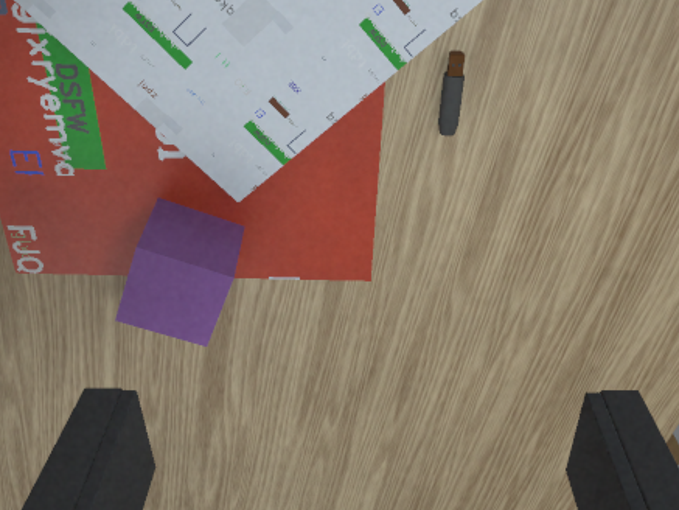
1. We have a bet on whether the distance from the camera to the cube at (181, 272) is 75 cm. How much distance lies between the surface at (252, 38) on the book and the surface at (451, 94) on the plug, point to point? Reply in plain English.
About 11.2 cm.
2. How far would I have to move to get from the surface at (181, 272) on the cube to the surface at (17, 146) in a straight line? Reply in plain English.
About 12.5 cm.
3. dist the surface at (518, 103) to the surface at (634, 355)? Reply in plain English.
Close to 22.5 cm.
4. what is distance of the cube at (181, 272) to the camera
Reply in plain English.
That's 38.6 cm.
